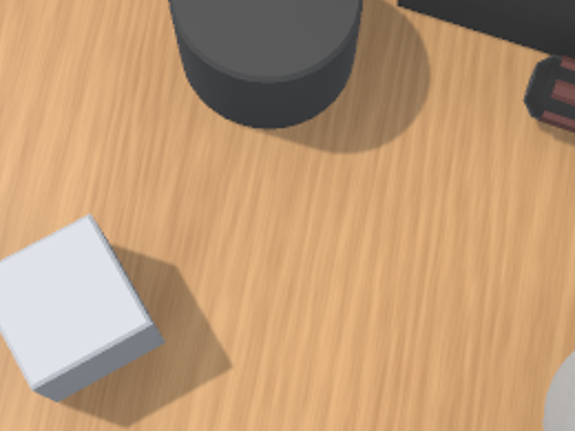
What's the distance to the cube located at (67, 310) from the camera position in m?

0.231 m

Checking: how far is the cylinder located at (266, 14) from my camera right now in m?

0.244 m

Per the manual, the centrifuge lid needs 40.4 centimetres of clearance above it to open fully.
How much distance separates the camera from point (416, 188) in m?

0.267 m

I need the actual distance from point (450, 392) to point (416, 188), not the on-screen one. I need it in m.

0.05 m

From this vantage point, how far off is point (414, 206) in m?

0.266 m

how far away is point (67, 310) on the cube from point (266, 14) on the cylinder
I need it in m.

0.077 m

